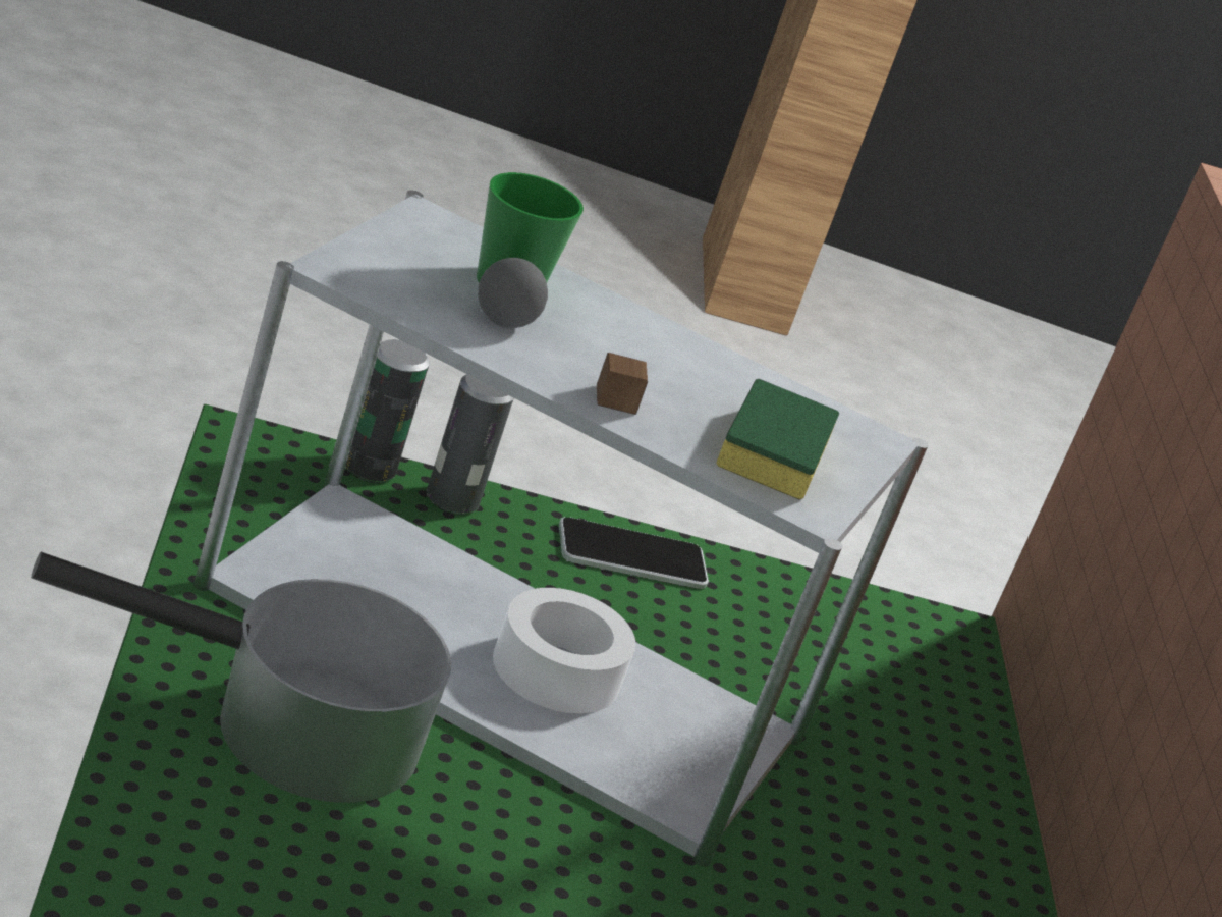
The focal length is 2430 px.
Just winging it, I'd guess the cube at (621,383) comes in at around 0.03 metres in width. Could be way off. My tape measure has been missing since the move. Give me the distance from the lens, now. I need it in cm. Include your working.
Physical span ≈ 3.7 cm
Opposite edges: (599, 377), (644, 389)
Span in pixels = √((644 − 599)² + (389 − 377)²) = 47 px
Distance from the camera = focal length × physical span ÷ span in pixels = 2430 × 3.7 ÷ 47 = 191.3 cm
